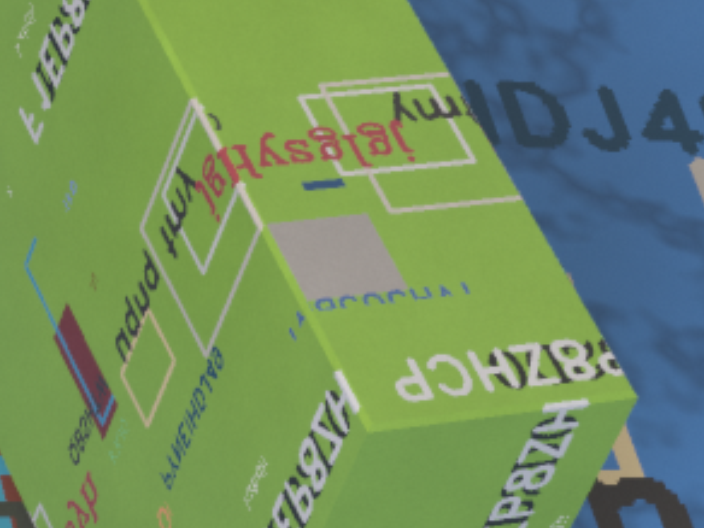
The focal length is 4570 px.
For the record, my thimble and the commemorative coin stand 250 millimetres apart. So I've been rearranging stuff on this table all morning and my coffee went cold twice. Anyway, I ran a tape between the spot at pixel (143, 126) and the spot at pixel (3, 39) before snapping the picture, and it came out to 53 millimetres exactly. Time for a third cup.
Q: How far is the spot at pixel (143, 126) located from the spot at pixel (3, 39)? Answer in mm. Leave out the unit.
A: 53
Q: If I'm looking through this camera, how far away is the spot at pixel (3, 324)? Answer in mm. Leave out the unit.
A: 797
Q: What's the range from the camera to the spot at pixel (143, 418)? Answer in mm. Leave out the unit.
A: 753
